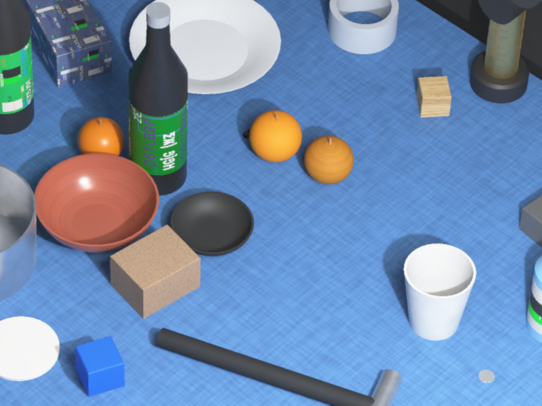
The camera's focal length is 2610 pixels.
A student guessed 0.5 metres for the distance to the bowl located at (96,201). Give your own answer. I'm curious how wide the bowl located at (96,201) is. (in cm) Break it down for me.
Distance from the camera ≈ 336.9 cm
Endpoints: (36, 206), (158, 198)
Size in the image = √((158 − 36)² + (206 − 198)²) = 122 px
Physical size = distance from the camera × size in the image ÷ focal length = 336.9 × 122 ÷ 2610 = 15.7 cm
